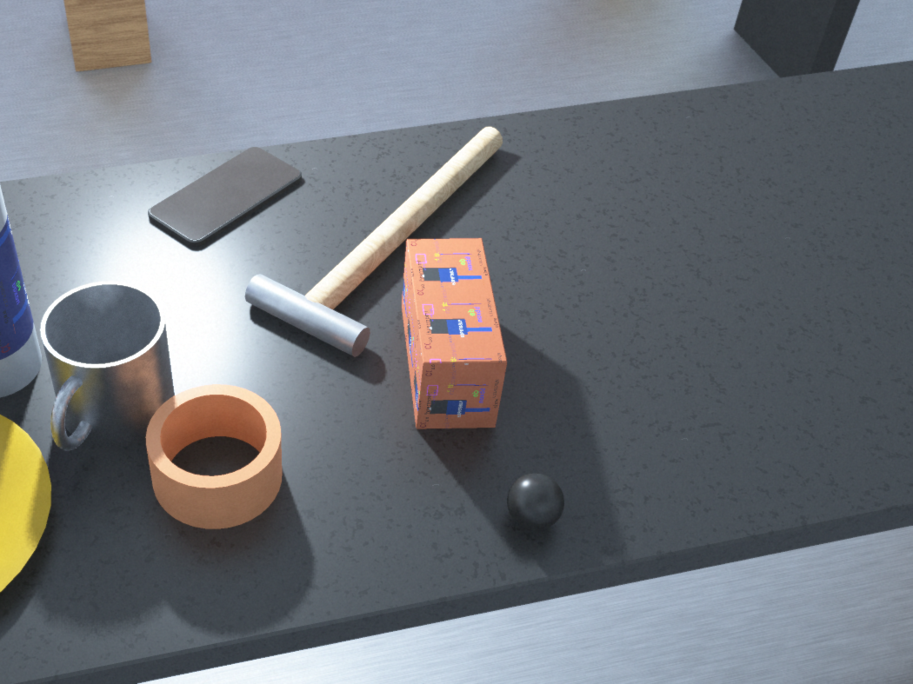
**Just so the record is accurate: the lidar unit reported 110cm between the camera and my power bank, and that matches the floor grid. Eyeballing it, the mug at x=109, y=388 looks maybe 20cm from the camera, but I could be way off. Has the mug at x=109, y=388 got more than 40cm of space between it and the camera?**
yes

